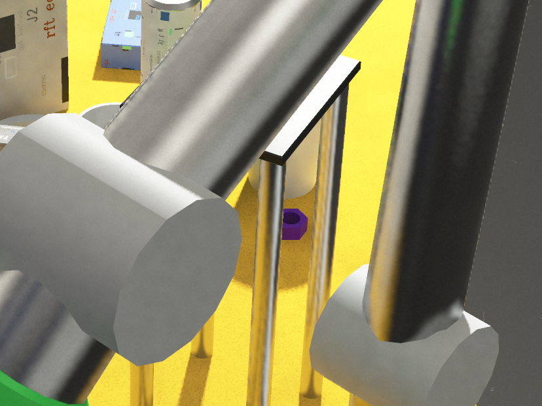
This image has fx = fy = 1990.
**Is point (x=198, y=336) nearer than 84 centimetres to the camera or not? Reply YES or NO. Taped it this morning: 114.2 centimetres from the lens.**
NO

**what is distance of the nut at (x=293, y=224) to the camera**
The camera is 123.7 centimetres from the nut at (x=293, y=224).

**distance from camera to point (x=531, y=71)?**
That's 242.4 centimetres.

